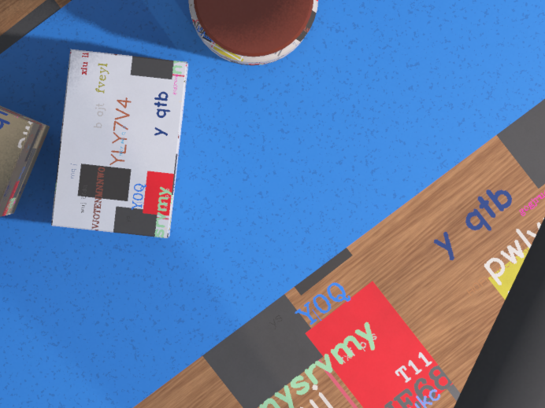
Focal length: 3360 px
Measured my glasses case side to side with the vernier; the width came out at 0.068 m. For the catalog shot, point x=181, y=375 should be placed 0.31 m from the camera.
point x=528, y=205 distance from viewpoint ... 2.35 m
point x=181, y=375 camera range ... 2.34 m
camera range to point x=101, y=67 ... 2.27 m
